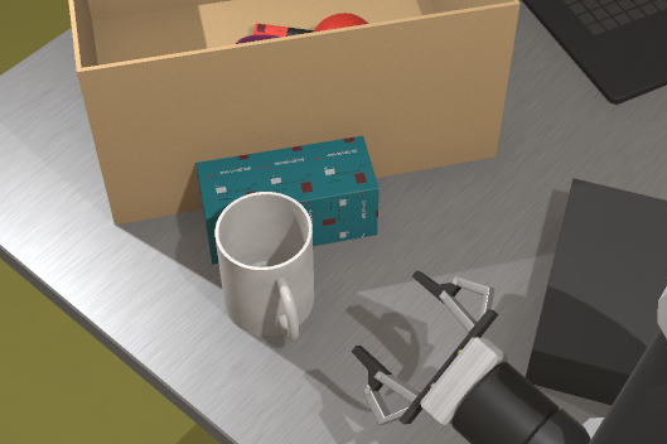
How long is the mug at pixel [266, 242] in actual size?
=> 13.5 centimetres.
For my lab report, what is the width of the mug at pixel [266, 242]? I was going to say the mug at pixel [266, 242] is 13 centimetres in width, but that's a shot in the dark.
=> 8.3 centimetres.
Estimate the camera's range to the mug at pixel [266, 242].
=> 112 centimetres.
